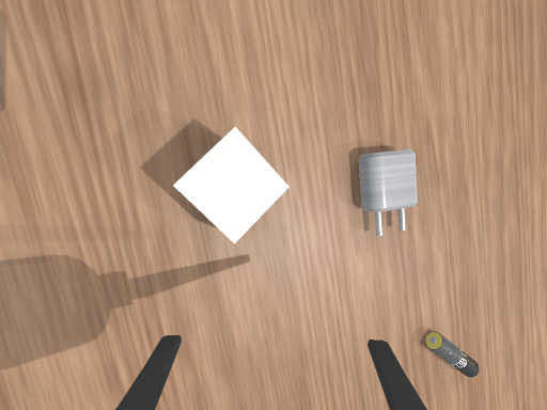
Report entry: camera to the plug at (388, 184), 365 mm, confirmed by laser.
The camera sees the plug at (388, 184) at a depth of 365 mm.
